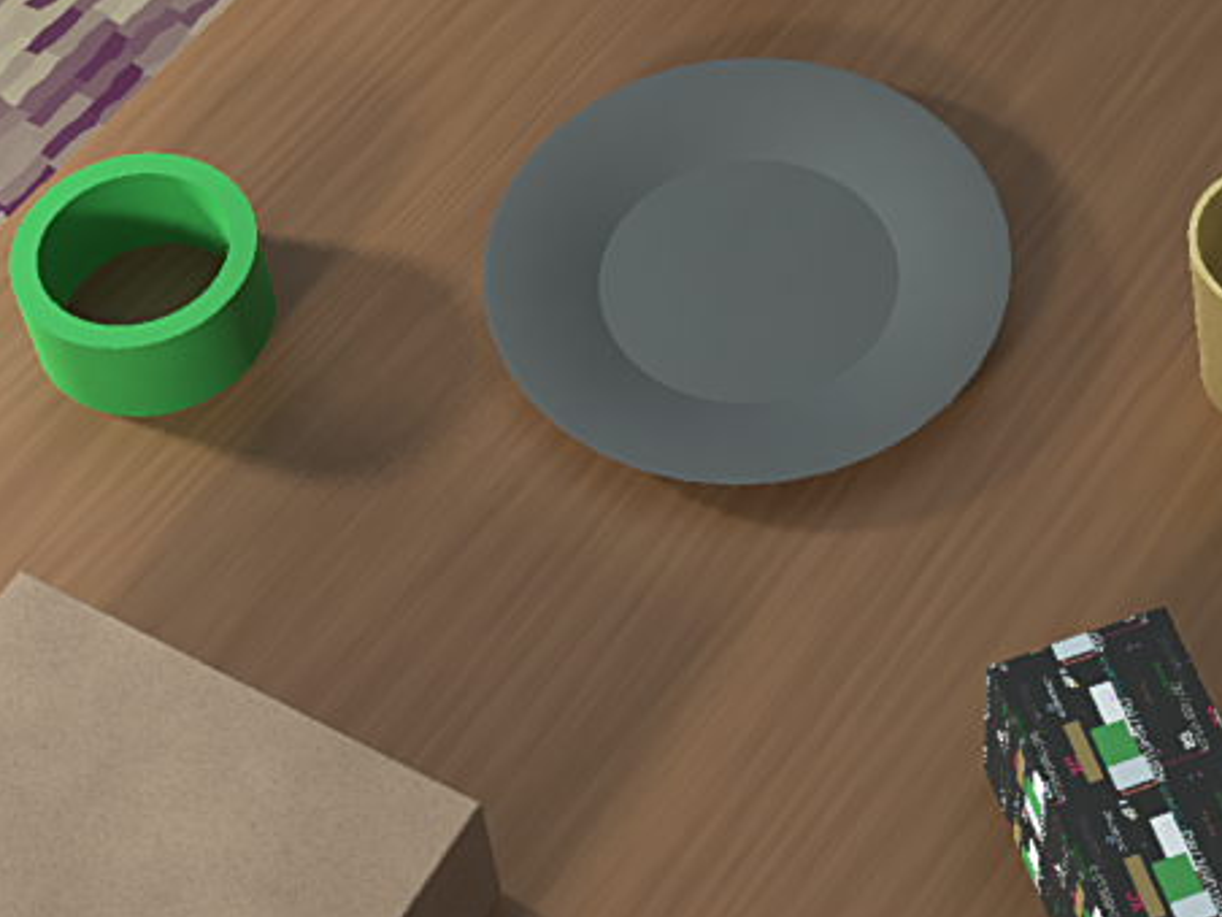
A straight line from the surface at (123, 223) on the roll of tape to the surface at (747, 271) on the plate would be 26 centimetres long.
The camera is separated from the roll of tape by 130 centimetres.
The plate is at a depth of 131 centimetres.
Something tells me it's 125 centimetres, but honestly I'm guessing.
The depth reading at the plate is 131 centimetres.
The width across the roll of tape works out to 9 centimetres.
